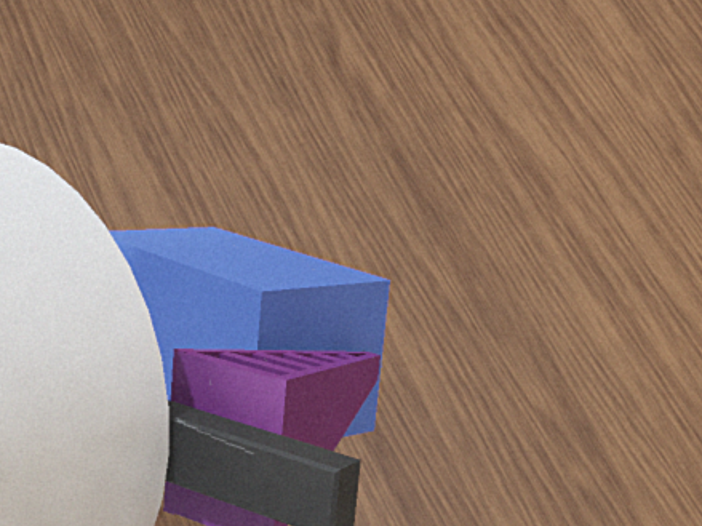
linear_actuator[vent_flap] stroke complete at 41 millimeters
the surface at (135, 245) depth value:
229 millimeters
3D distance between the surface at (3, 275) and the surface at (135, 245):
87 millimeters
